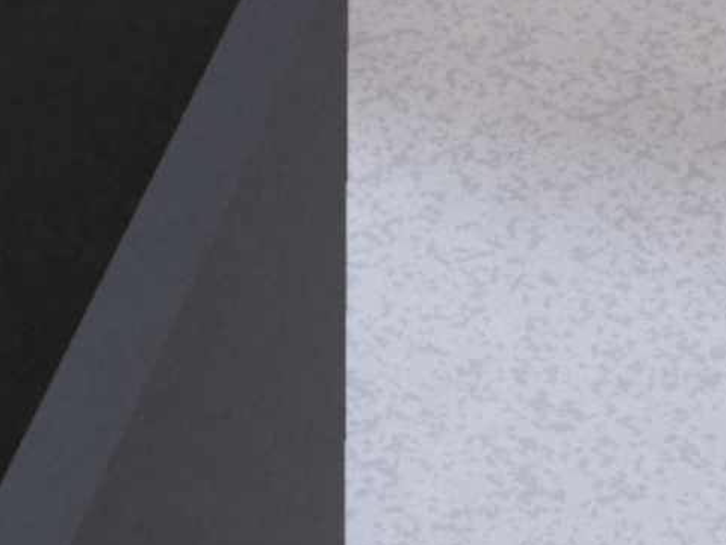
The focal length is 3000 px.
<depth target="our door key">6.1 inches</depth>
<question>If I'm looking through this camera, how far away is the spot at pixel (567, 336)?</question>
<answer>18 inches.</answer>
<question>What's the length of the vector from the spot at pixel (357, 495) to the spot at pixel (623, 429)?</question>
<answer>1.6 inches.</answer>
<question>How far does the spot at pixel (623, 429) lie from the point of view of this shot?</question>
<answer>17.5 inches.</answer>
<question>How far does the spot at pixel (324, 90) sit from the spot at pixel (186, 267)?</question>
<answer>1.8 inches.</answer>
